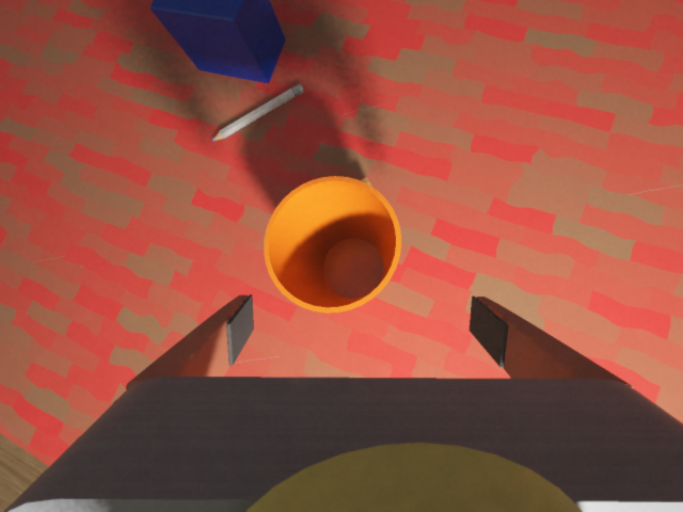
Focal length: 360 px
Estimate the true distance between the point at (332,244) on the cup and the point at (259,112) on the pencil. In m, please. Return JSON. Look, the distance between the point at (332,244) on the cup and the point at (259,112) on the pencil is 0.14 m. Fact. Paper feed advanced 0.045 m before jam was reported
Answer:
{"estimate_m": 0.14}
